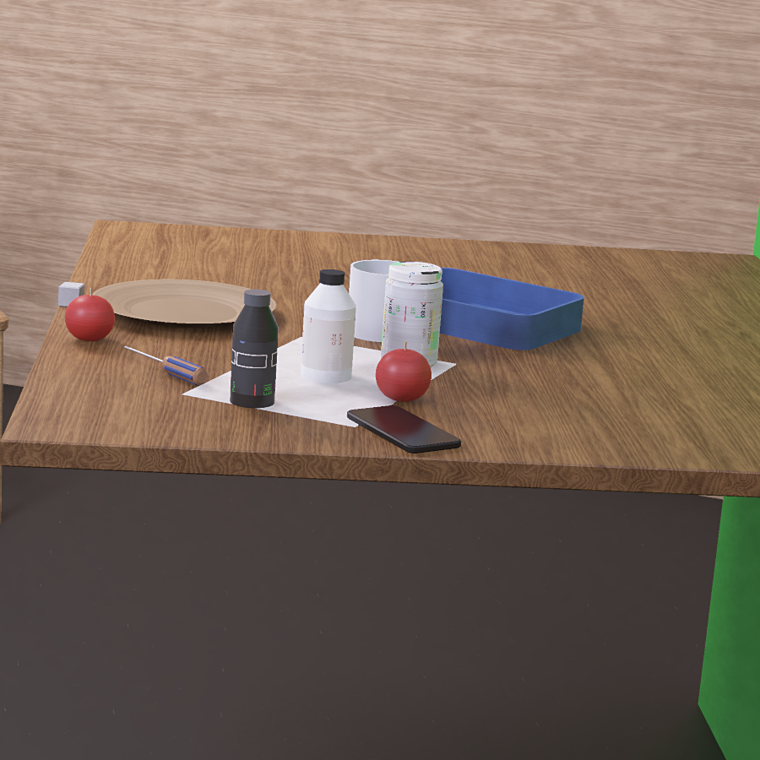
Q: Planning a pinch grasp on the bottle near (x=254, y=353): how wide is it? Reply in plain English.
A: About 5 cm across.
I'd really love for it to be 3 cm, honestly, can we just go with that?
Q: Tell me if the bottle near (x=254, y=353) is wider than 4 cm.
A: Yes
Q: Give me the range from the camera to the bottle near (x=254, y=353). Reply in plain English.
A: It's about 211 cm away.
